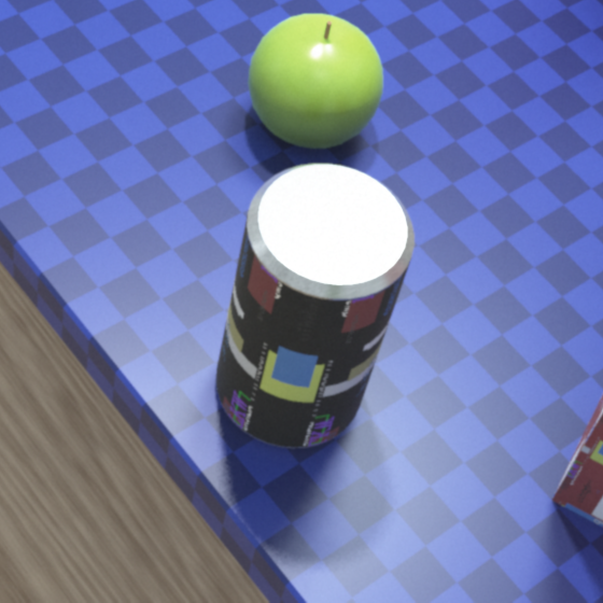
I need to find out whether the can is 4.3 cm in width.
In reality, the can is 6.4 cm wide.
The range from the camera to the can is 58.8 cm.
